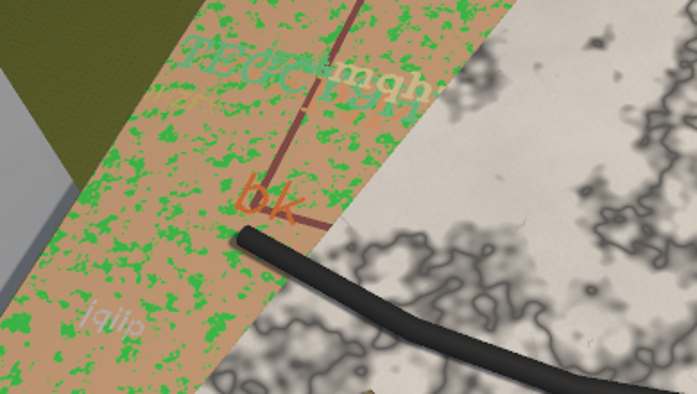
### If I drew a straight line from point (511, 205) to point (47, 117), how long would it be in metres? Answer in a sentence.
I'd say 1.424 m.

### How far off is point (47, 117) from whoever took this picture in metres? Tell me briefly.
Roughly 1.558 m.

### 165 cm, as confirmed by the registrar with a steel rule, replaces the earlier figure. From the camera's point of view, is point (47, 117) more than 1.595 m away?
yes

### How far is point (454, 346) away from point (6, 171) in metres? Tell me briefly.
Straight line: 0.555 m.

